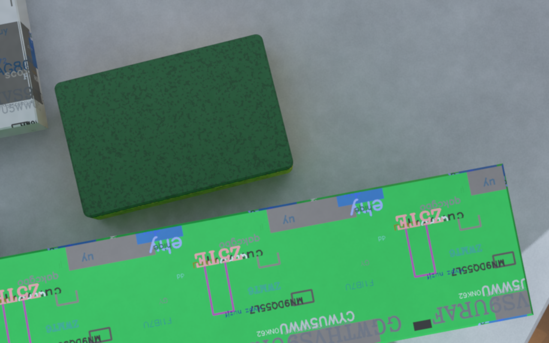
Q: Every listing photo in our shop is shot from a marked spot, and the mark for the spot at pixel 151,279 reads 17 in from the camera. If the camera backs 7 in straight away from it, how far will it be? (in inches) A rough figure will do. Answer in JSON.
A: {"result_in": 24}
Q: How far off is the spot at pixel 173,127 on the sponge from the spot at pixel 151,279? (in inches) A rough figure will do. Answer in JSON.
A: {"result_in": 6}
